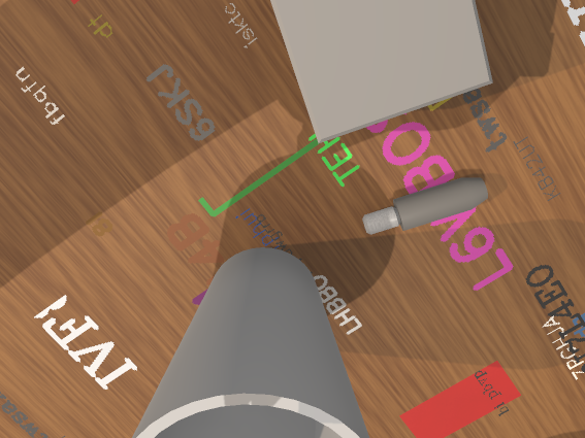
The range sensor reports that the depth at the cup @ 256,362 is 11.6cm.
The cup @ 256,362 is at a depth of 11.6cm.
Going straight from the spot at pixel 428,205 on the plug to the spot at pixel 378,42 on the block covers 6.8cm.
